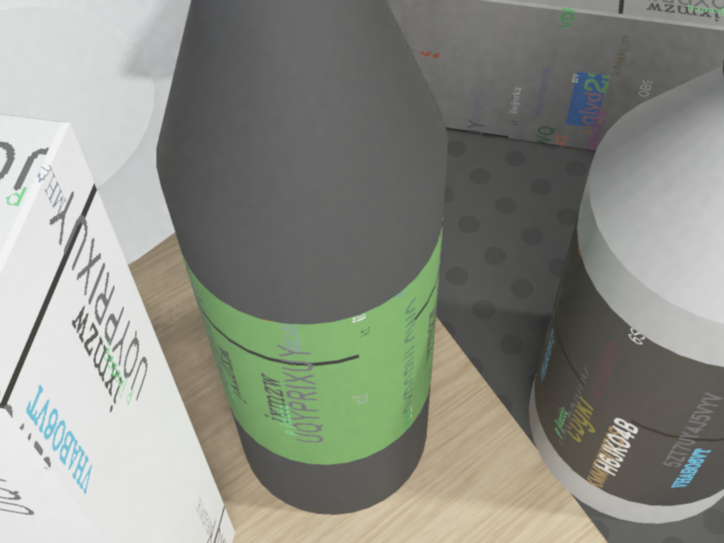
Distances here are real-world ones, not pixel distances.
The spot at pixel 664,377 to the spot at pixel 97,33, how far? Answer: about 11.4 inches
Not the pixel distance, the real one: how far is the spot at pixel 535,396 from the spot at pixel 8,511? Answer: about 6.7 inches
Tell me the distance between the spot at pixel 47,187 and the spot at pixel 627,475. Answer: about 7.5 inches
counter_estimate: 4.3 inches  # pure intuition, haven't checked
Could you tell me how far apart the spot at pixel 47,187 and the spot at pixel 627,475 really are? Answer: about 7.5 inches
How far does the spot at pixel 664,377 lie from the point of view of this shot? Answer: about 8.9 inches
